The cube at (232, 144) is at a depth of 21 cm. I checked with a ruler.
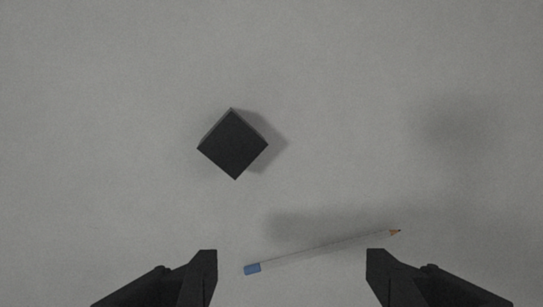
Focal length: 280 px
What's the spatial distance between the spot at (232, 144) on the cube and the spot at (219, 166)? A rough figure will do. 2 cm
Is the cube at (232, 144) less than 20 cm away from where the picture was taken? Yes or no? No
